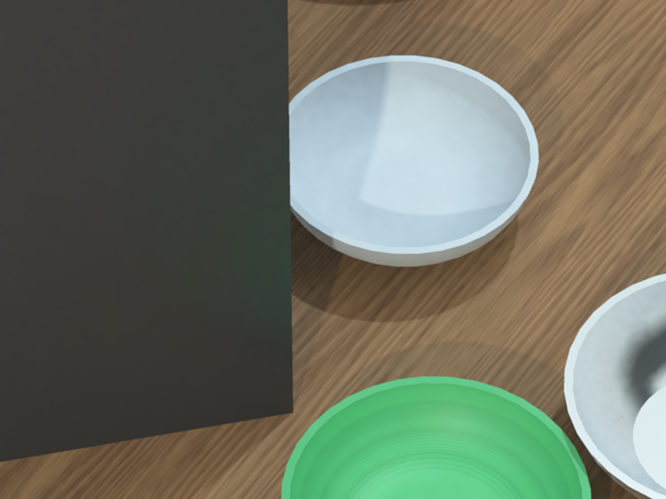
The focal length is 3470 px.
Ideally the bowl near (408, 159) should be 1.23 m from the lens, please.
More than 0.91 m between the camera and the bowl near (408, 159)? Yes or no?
Yes

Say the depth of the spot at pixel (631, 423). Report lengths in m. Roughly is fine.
1.24

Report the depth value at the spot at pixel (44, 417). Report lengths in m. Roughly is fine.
1.22

